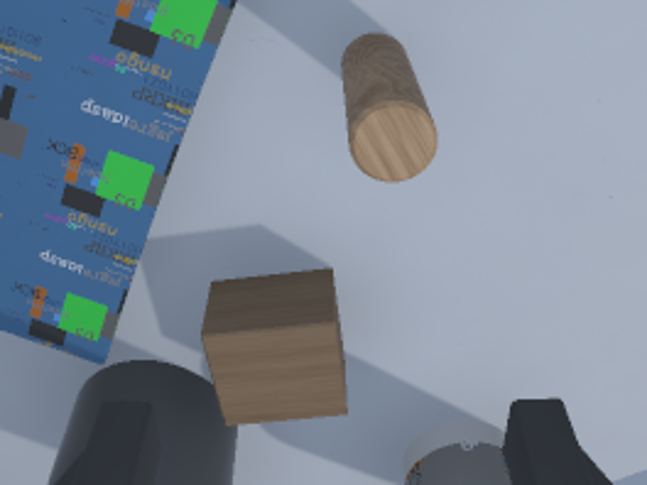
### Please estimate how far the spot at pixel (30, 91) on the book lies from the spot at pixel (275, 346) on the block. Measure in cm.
12.8cm.

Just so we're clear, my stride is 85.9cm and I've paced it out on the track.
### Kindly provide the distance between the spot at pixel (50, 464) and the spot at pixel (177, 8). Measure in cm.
24.4cm.

